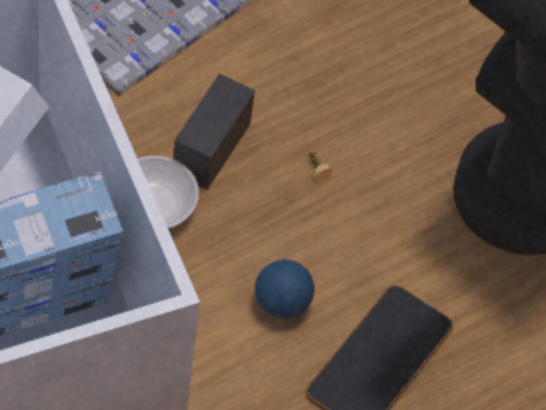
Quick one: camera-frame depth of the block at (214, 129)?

Roughly 2.16 metres.

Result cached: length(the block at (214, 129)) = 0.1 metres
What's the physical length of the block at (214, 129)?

0.1 metres.

